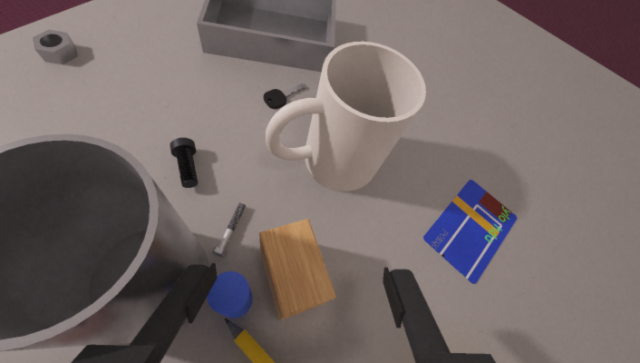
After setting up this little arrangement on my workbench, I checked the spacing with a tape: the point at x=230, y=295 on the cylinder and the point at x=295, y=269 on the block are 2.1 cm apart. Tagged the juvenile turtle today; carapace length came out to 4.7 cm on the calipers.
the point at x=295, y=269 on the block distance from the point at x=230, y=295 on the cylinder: 2.1 cm
